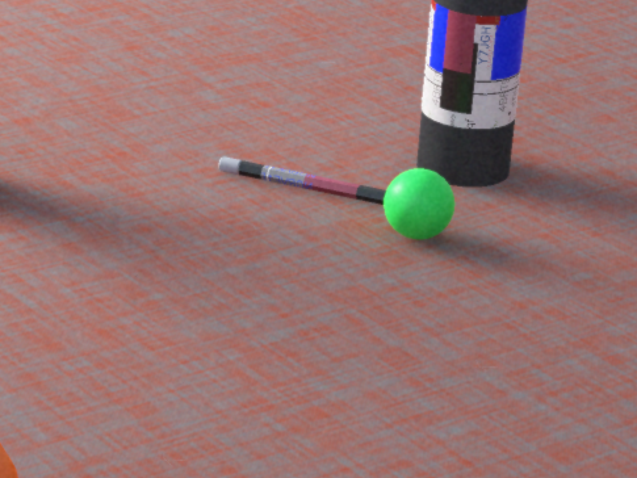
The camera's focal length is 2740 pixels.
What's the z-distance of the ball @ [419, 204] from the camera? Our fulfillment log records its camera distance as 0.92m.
0.92m.

